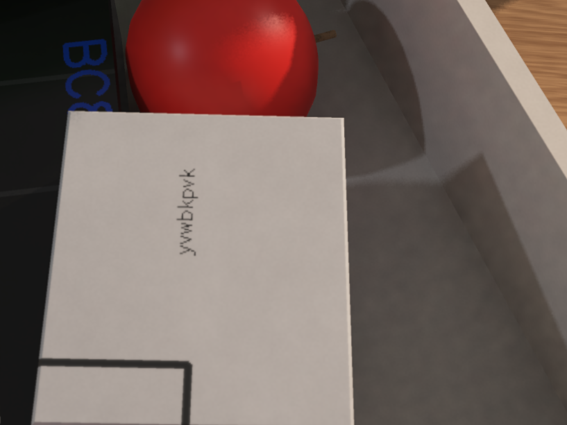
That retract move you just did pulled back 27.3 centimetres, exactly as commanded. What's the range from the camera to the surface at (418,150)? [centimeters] 33.3 centimetres.
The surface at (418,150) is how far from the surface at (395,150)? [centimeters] 0.8 centimetres.
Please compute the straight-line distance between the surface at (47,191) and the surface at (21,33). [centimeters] 5.6 centimetres.
